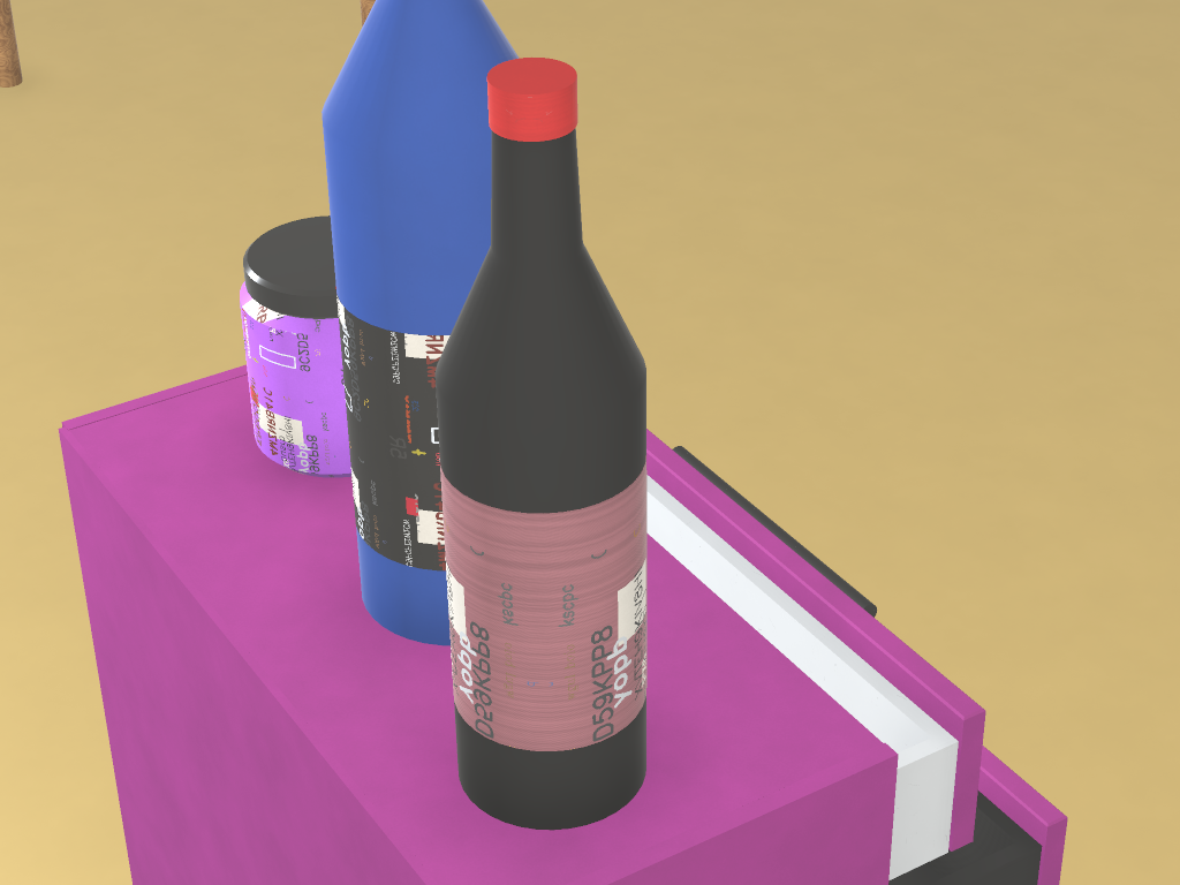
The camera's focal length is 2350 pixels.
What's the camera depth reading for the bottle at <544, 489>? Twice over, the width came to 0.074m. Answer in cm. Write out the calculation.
Actual size ~ 7.4 cm (given)
Opposite edges: (439, 443), (645, 443)
Size in pixels = 645 - 439 = 206 px
Distance from the camera = focal length * actual size / size in pixels = 2350 * 7.4 / 206 = 84.4 cm
